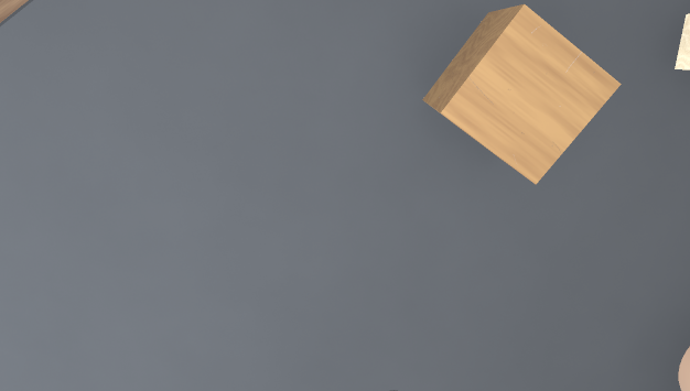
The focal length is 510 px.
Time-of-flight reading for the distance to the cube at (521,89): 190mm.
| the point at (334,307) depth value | 271mm |
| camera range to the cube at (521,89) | 190mm |
